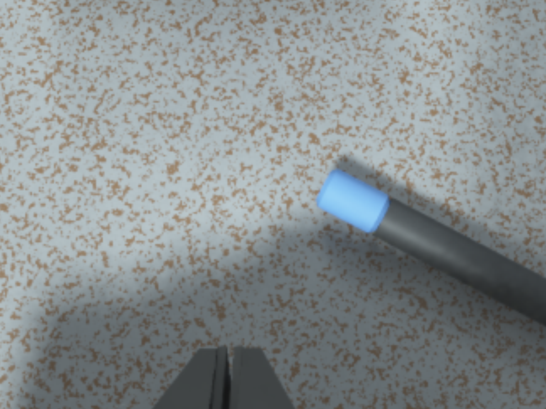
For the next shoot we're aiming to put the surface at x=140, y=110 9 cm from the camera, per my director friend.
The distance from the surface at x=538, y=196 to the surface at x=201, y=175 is 7 cm.
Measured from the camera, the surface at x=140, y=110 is 14 cm away.
